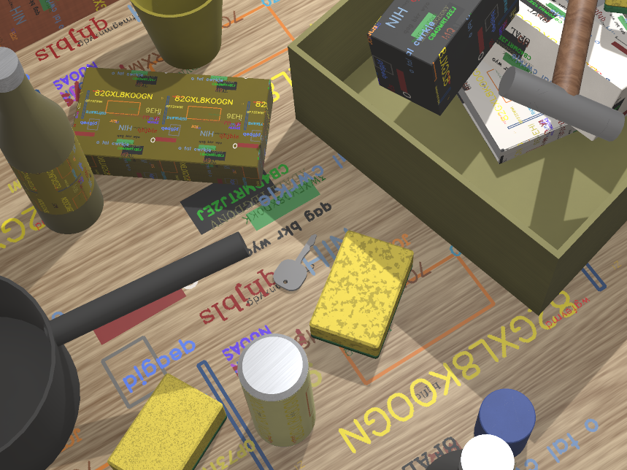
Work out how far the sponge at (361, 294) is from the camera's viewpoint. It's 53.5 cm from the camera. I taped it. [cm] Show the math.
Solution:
Distance from the camera ~ 53.5 cm (given)
No estimate is needed, so the answer is 53.5 cm.
